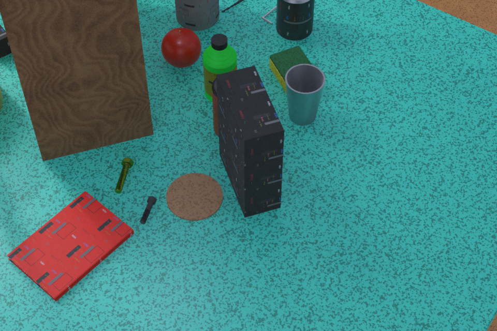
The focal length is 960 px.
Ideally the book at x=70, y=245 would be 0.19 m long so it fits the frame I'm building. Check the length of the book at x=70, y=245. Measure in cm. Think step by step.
Distance from the camera ≈ 162.8 cm
Opposite edges: (30, 278), (108, 210)
Size in pixels = √((108 - 30)² + (278 - 210)²) = 103 px
Physical size = distance from the camera · size in pixels / focal length = 162.8 · 103 / 960 = 17.5 cm
